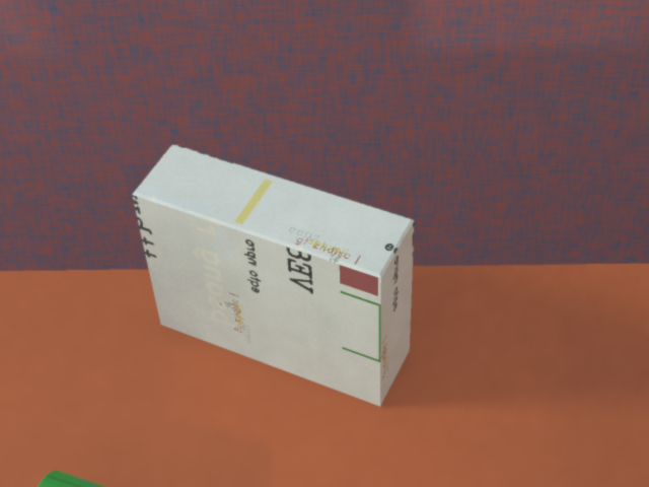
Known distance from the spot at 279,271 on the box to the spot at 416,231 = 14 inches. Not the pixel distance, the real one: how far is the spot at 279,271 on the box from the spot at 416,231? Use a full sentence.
The straight-line distance between the spot at 279,271 on the box and the spot at 416,231 is 14 inches.
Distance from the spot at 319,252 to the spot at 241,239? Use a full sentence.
Going straight from the spot at 241,239 to the spot at 319,252 covers 0.8 inches.
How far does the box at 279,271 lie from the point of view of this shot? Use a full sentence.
The box at 279,271 has a depth from the camera of 11.4 inches.
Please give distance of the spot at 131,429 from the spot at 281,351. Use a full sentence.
Going straight from the spot at 131,429 to the spot at 281,351 covers 1.8 inches.
